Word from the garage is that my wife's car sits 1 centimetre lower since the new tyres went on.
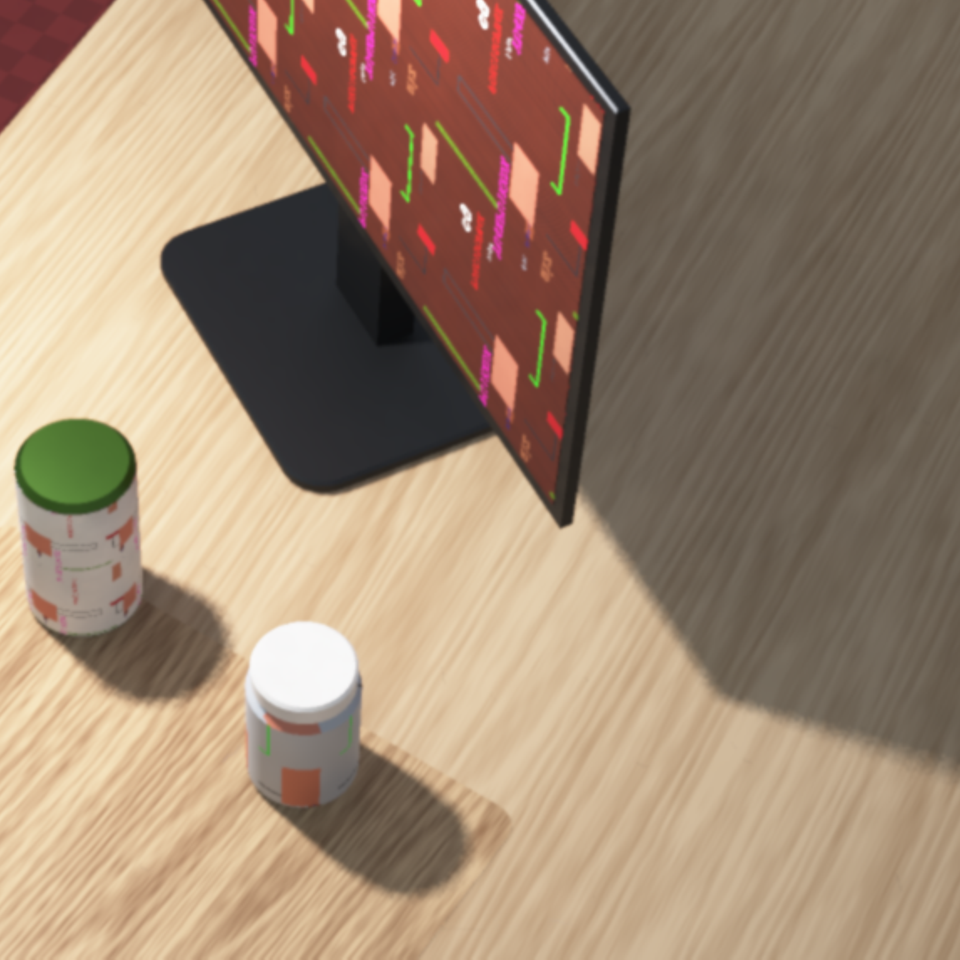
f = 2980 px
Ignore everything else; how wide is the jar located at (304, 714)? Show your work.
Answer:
Distance from the camera ≈ 155.1 cm
Opposite edges: (247, 714), (361, 714)
Span in pixels = 361 - 247 = 114 px
True span = distance from the camera * span in pixels / focal length = 155.1 * 114 / 2980 = 5.9 cm
